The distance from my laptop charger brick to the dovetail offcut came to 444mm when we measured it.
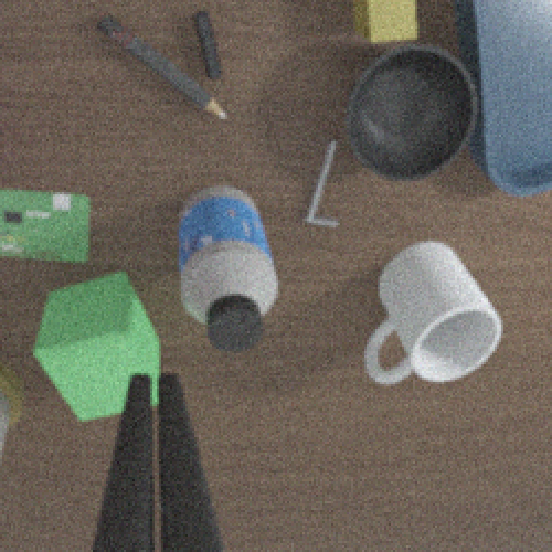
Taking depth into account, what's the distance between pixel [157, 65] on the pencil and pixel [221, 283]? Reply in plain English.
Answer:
approx 131mm
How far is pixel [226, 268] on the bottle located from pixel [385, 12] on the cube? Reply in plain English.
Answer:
It comes to 170mm.
